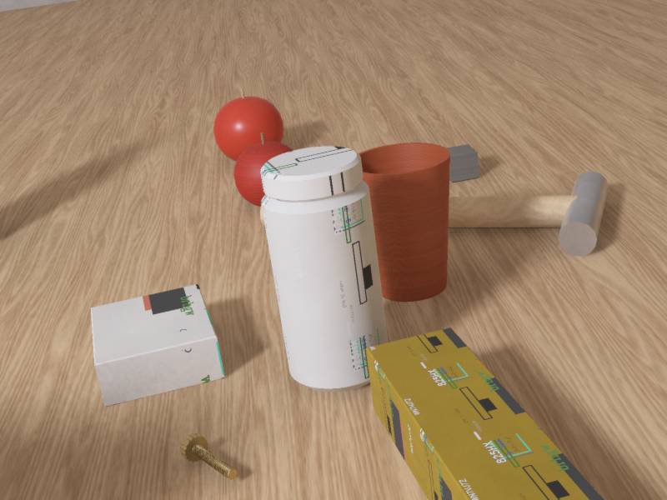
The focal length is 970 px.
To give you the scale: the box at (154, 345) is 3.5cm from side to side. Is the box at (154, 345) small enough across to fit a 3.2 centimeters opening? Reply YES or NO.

NO

